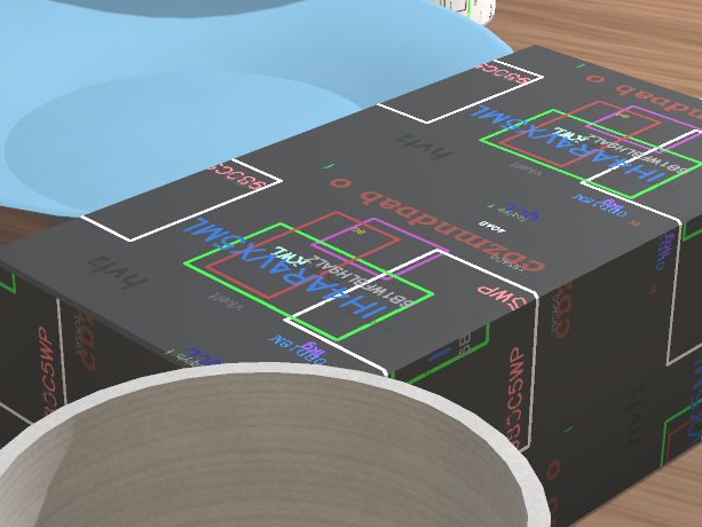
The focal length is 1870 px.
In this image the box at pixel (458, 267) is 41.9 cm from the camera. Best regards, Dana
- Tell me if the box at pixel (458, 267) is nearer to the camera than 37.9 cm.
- no
